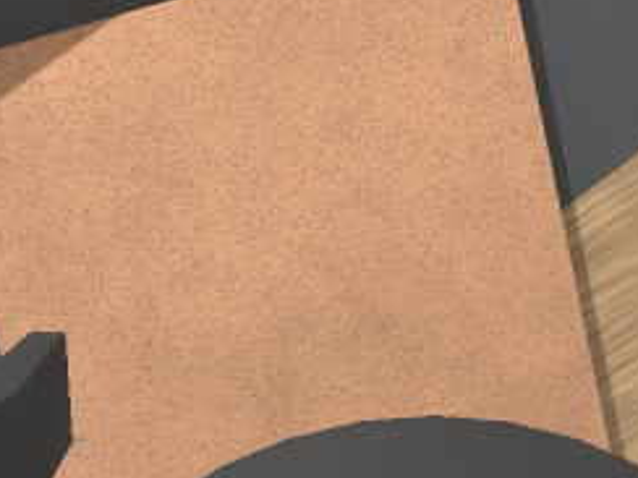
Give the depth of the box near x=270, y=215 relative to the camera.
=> 323 mm
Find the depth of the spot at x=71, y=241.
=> 323 mm
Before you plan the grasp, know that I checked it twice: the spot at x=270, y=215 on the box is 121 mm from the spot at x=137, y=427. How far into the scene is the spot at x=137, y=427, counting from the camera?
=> 375 mm
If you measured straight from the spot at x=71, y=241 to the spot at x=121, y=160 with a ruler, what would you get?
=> 44 mm
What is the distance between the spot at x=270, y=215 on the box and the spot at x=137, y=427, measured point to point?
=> 121 mm
